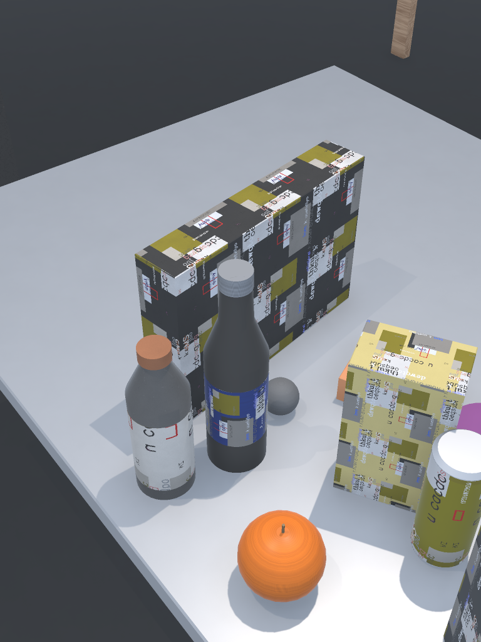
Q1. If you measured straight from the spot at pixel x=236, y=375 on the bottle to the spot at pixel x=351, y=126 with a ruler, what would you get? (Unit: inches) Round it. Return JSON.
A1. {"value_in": 29}

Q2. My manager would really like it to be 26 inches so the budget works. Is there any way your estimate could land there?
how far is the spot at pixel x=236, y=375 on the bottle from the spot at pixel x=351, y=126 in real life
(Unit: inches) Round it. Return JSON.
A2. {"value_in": 29}

